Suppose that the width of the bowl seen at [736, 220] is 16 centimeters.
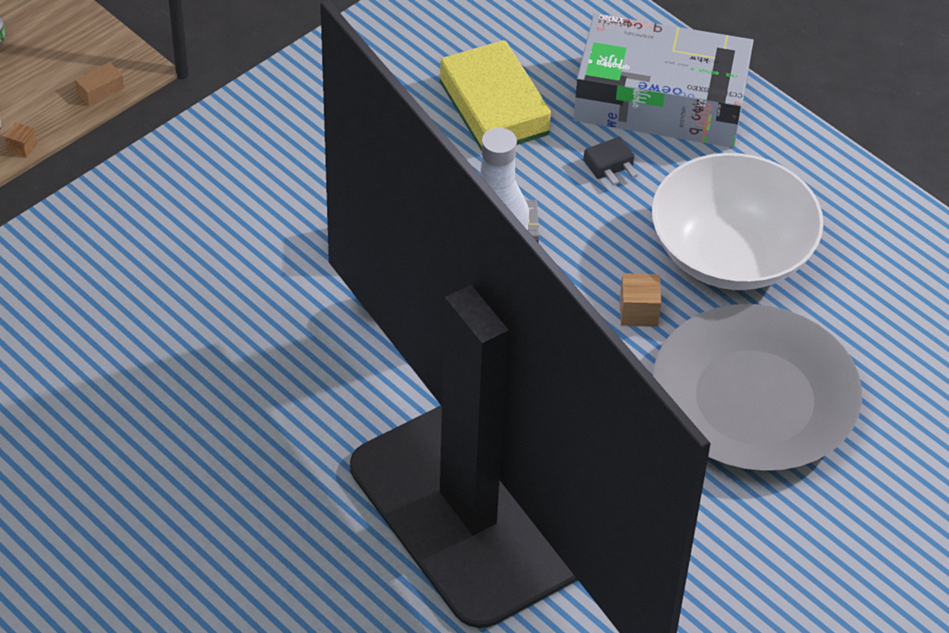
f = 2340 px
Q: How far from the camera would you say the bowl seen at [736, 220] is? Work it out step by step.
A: Physical size ≈ 16.0 cm (as stated)
Opposite edges: (653, 221), (822, 221)
Size in the image = 822 - 653 = 169 px
Distance from the camera = focal length · physical size / size in the image = 2340 · 16.0 / 169 = 221.5 cm
